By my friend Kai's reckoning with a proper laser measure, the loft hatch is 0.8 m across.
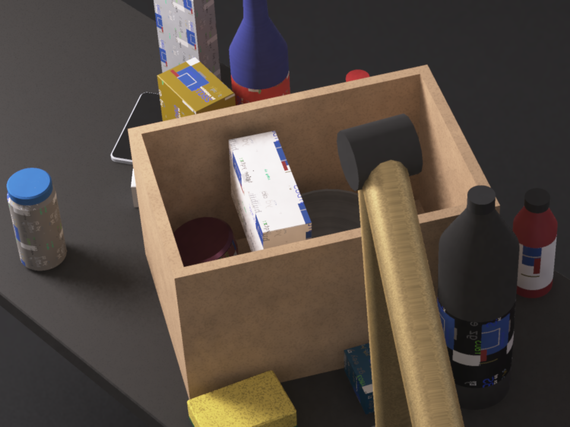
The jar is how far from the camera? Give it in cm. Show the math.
True size ~ 6.0 cm
Edges: (13, 223), (59, 214)
Apparent size = sqrt((59 - 13)**2 + (223 - 214)**2) = 47 px
Focal length ~ 1790 px
Distance from the camera = focal length * true size / apparent size = 1790 * 6.0 / 47 = 228.5 cm
